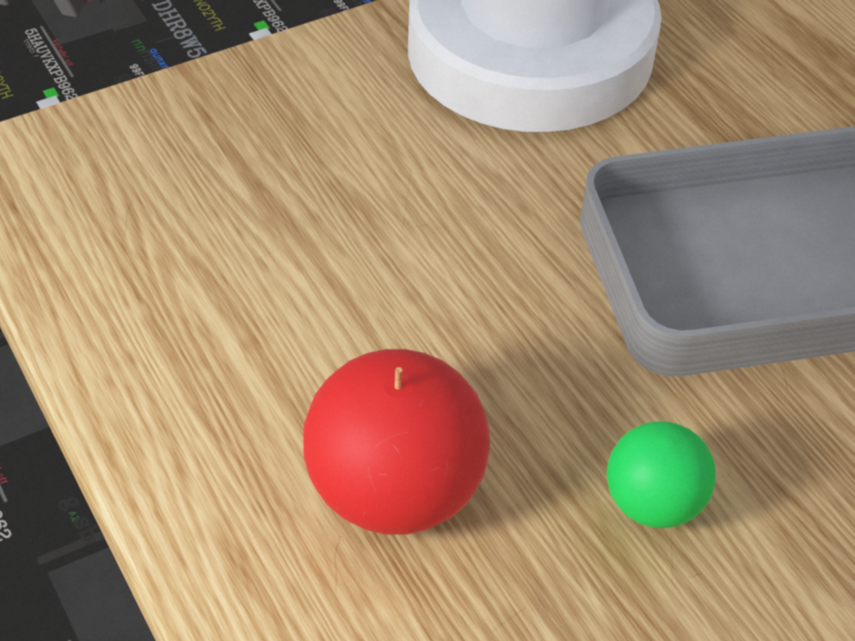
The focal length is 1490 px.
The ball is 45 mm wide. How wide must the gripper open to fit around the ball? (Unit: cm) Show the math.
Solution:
True size ≈ 4.5 cm, as given
Answer: 4.5 cm
